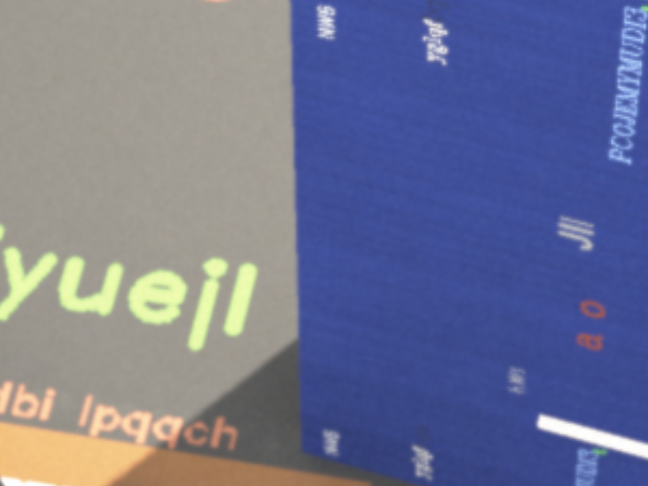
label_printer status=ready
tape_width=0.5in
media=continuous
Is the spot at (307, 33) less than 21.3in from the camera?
Yes.
